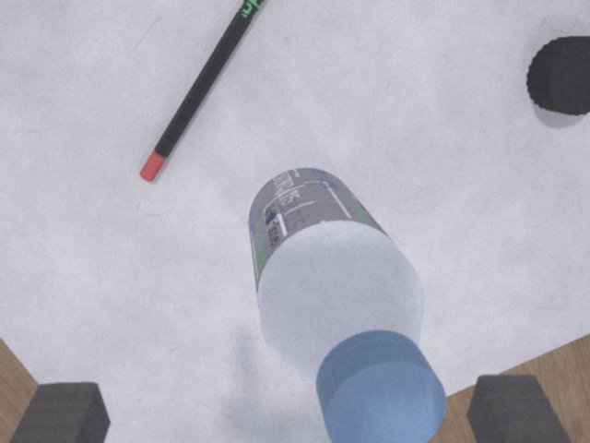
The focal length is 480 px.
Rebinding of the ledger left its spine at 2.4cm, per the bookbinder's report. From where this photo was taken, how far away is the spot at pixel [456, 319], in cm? about 29.2cm
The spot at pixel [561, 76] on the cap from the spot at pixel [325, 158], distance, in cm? about 11.8cm
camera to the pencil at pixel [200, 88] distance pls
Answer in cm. about 22cm
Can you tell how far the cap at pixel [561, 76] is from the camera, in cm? about 22.8cm
